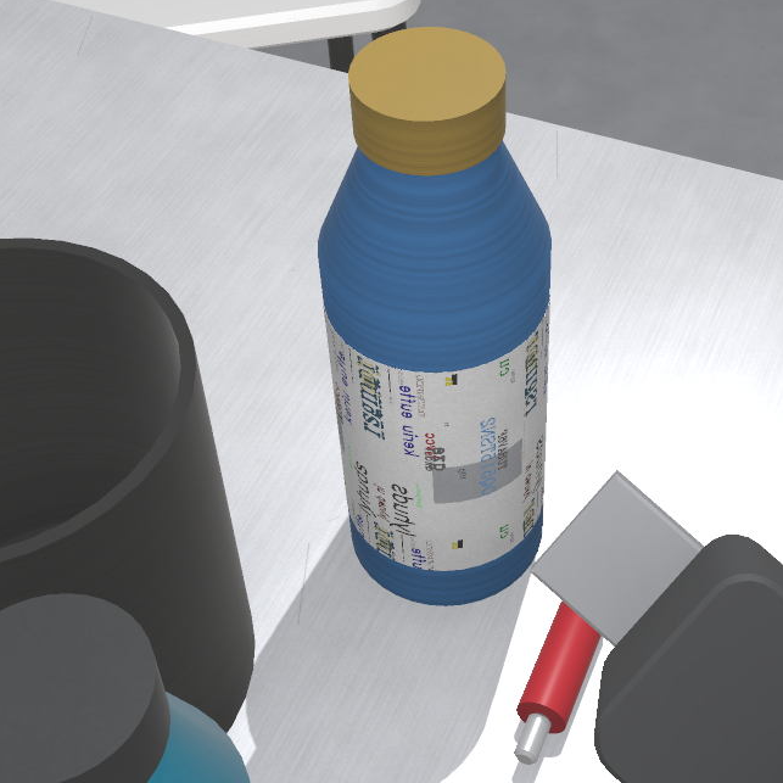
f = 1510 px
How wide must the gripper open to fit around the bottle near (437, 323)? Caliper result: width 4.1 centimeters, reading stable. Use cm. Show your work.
Real size = 4.1 cm (given)
Answer: 4.1 cm
